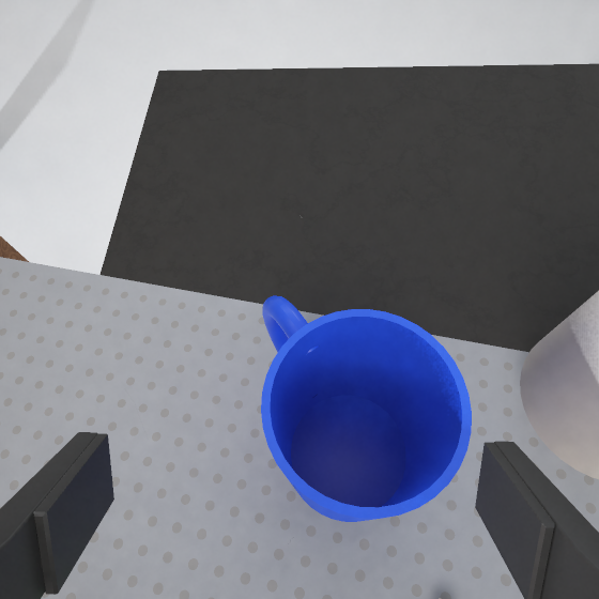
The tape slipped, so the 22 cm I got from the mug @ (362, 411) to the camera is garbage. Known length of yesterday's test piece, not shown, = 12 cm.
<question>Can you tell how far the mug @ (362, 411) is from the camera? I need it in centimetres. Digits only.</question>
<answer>25</answer>
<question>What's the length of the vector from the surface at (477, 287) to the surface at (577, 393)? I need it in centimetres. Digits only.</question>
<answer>10</answer>
